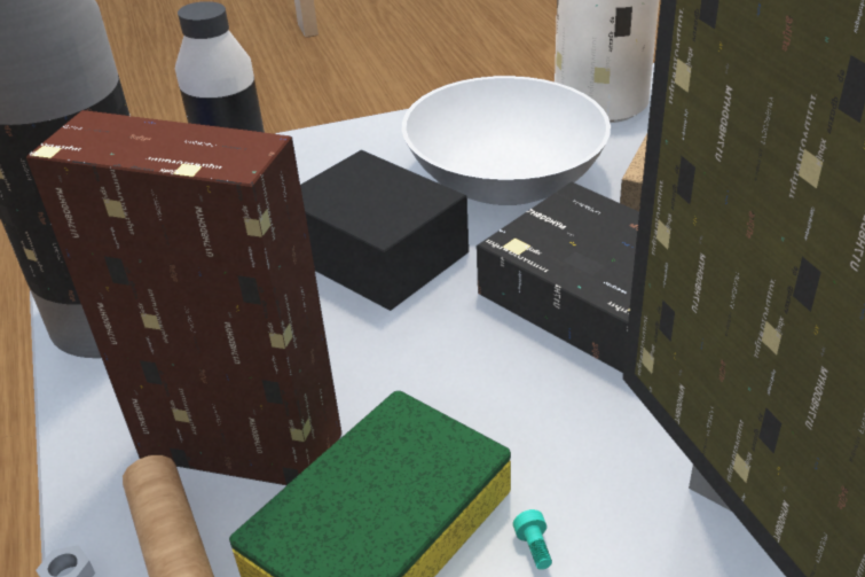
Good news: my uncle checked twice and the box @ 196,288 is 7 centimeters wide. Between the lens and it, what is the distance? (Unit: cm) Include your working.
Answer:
Physical size = 7.0 cm, as given
Endpoints: (85, 314), (316, 275)
Apparent size = √((316 − 85)² + (314 − 275)²) = 234 px
Focal length ≈ 940 px
Distance = focal length × physical size ÷ apparent size = 940 × 7.0 ÷ 234 = 28.1 cm
